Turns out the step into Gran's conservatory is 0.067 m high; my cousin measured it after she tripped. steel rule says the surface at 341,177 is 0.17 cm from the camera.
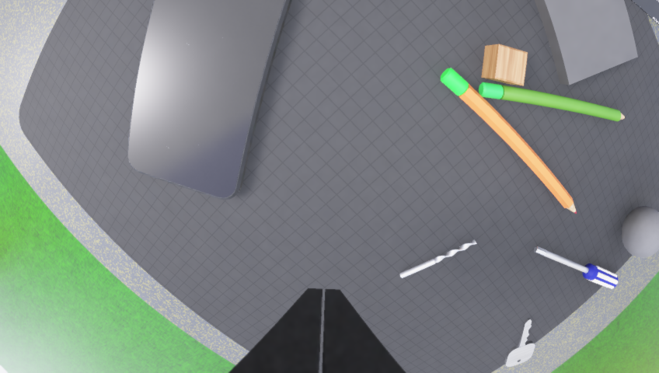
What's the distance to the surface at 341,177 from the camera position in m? Roughly 0.166 m. The 0.17 cm figure must have the wrong number or unit.
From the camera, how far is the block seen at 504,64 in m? about 0.126 m
